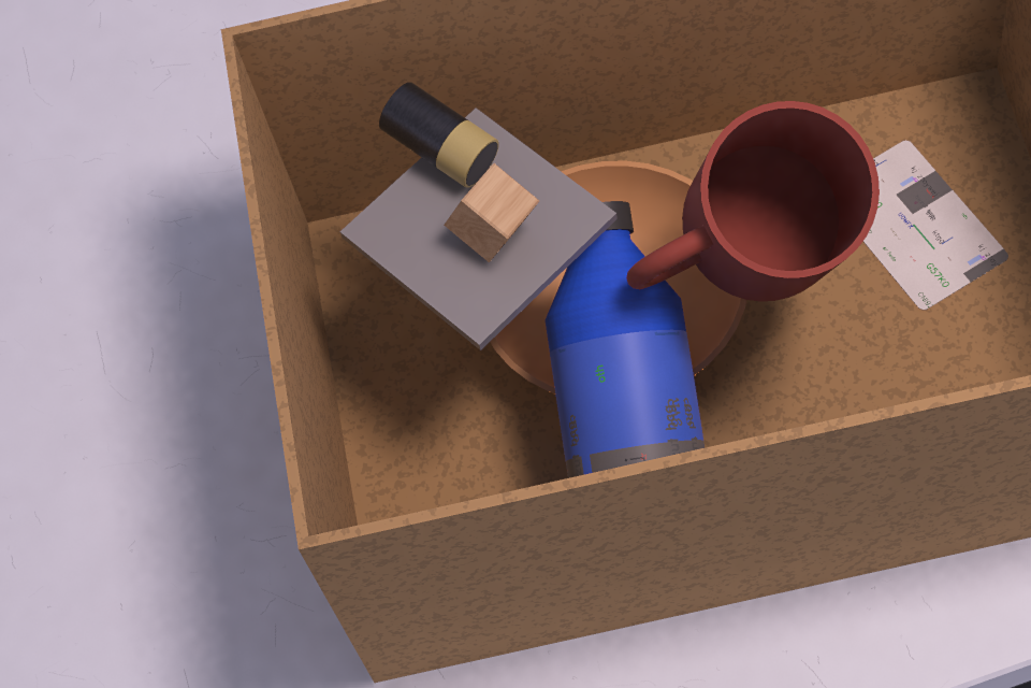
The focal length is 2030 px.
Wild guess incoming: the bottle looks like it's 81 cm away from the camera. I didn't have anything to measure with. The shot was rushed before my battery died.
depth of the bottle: 90 cm
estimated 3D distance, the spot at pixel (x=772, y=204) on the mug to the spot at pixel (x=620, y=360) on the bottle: 10.9 cm
